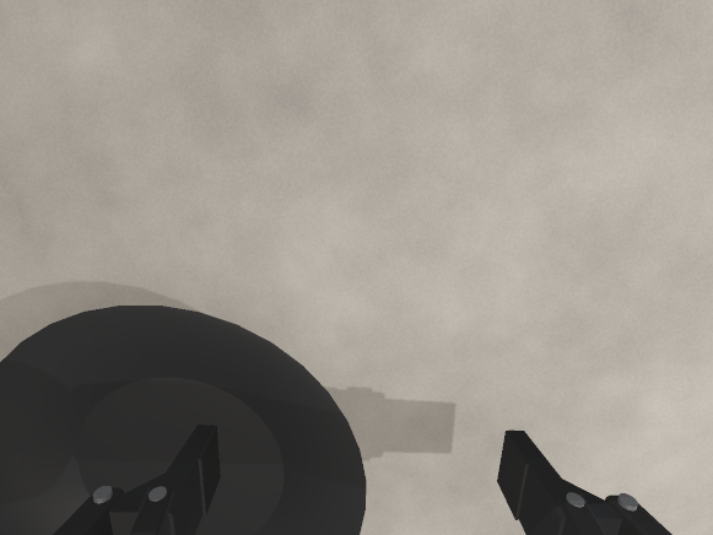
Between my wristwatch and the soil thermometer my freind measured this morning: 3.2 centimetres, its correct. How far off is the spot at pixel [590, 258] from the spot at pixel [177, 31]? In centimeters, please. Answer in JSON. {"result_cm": 16}
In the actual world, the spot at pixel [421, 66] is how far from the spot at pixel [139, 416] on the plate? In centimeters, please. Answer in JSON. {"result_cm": 17}
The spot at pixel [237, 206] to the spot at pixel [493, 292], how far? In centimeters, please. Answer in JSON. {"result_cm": 10}
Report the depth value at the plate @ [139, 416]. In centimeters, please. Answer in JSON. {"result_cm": 16}
